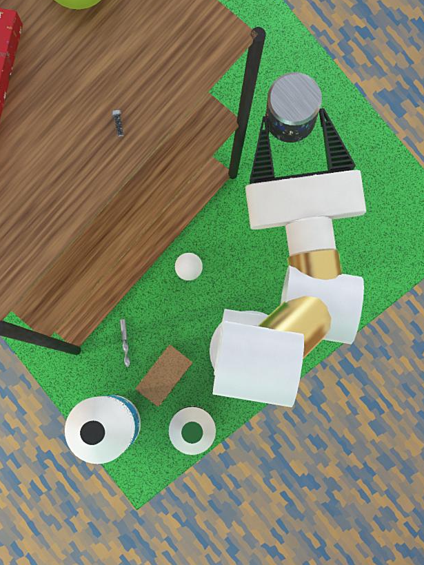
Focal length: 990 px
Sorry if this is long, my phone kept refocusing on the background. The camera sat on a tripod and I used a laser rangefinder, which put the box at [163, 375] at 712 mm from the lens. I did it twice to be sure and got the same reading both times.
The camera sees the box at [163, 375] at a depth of 712 mm.
